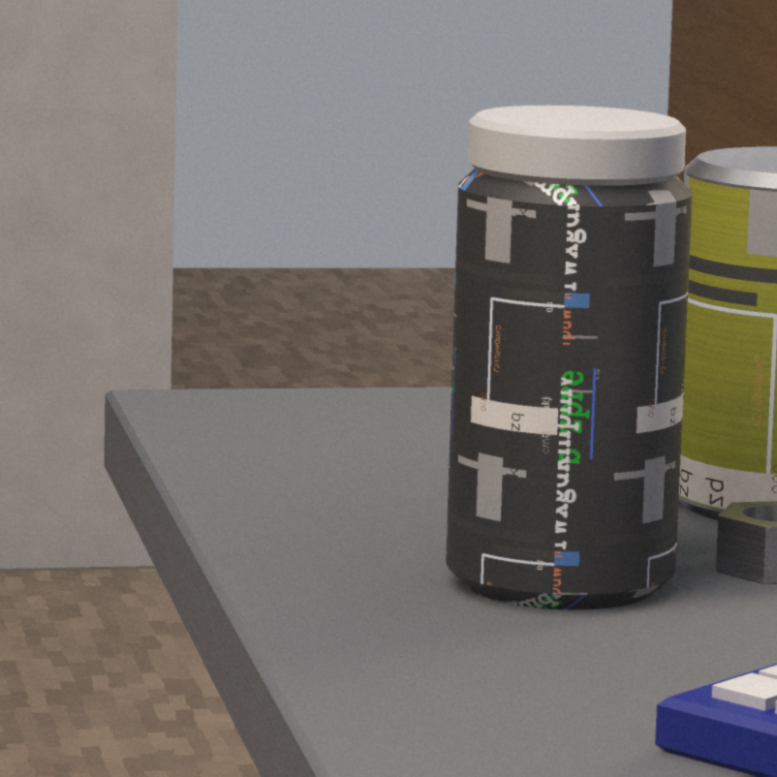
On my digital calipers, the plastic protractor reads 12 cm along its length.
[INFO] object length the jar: 14 cm
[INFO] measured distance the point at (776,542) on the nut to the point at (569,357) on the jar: 10 cm
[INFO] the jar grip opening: 6 cm
